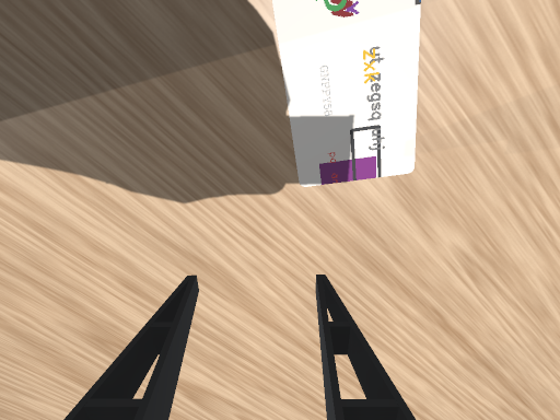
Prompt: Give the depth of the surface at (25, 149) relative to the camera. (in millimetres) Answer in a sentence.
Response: It's 173 mm away.

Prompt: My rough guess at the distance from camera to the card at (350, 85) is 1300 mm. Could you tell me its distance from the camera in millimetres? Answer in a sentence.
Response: It's about 155 mm away.

